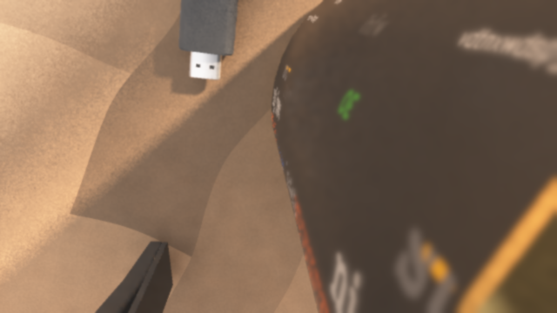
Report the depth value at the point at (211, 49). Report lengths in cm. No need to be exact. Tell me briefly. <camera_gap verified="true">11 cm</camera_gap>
Based on your figure, 11 cm.
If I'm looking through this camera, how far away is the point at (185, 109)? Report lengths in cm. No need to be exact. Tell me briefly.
12 cm from the camera.
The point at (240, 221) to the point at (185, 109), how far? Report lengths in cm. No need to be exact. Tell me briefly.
Straight line: 4 cm.
